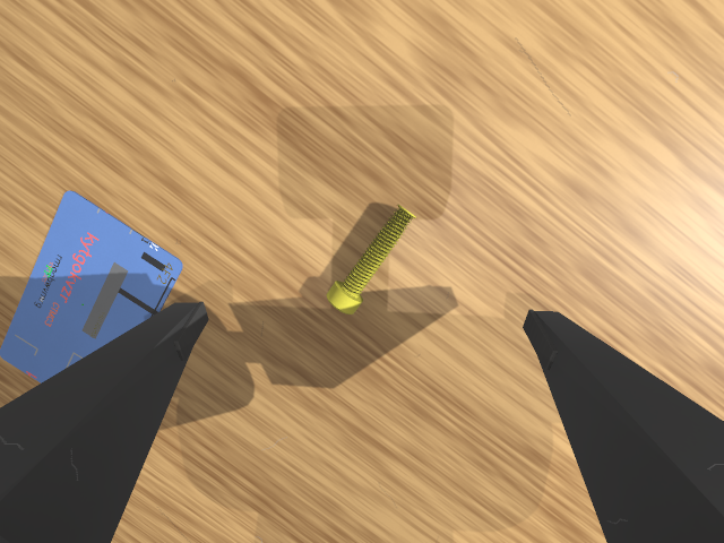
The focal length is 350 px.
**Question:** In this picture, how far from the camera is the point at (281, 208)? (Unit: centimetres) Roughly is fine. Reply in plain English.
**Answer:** That's 13 centimetres.

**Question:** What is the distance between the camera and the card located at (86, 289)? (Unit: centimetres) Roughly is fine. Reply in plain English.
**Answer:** Somewhere near 14 centimetres.

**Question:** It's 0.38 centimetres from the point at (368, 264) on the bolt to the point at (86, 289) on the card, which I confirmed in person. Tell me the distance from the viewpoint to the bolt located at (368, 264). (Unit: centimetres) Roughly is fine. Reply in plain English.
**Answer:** It's 12 centimetres away.

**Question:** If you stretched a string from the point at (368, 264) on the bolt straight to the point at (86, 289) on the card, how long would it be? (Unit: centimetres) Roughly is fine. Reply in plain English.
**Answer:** About 12 centimetres, going by the photo. Is 0.38 centimetres a typo?

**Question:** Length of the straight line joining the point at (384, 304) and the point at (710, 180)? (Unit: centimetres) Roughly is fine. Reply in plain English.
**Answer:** Just about 12 centimetres.

